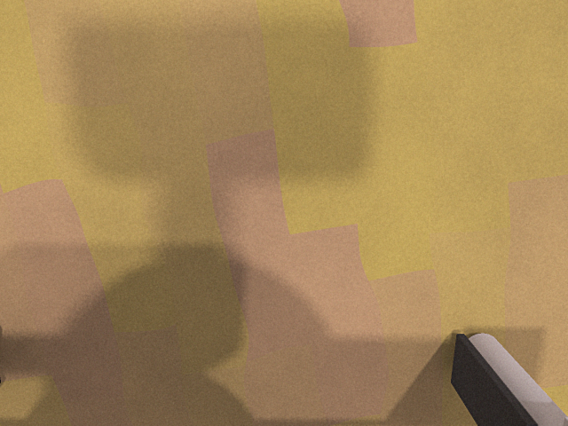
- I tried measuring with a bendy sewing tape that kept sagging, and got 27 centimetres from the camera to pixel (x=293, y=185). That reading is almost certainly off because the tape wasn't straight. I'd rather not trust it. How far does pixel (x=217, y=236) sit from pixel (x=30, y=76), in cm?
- 5.2 centimetres
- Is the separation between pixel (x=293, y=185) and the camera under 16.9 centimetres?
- Yes
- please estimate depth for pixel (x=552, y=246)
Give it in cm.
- 10.6 centimetres
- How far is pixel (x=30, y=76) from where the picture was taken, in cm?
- 9.6 centimetres
